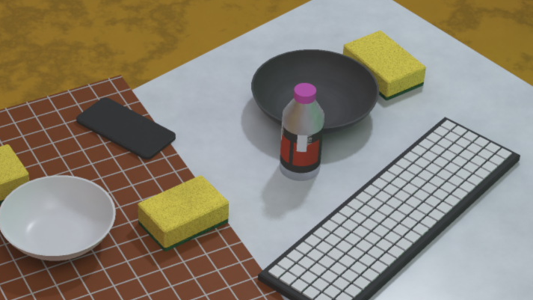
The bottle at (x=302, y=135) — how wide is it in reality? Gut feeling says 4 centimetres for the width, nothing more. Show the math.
Distance: about 192.4 cm
Endpoints: (282, 130), (322, 133)
Apparent size = sqrt((322 - 282)^2 + (133 - 130)^2) = 40 px
Focal length: about 1390 px
Real size = distance * apparent size / focal length = 192.4 * 40 / 1390 = 5.5 cm
